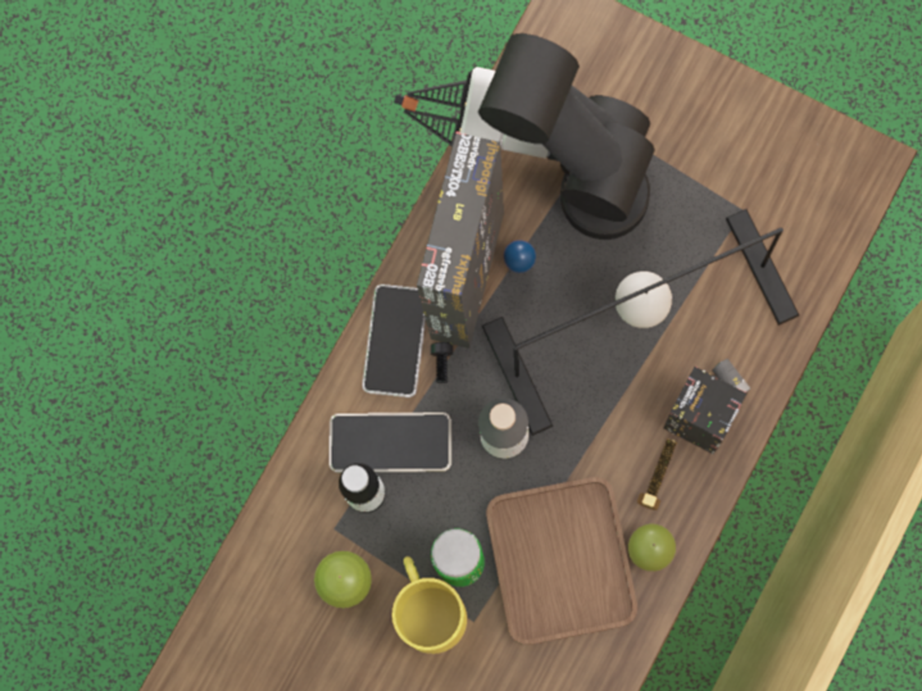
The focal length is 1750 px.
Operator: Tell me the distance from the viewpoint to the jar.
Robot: 2.12 m
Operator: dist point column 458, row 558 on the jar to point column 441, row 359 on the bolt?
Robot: 0.29 m
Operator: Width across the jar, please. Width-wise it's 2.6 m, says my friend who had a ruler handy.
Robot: It looks closer to 0.06 m, so I'd double-check that 2.6 m.
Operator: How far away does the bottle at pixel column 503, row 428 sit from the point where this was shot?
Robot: 2.13 m
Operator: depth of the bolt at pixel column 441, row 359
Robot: 2.28 m
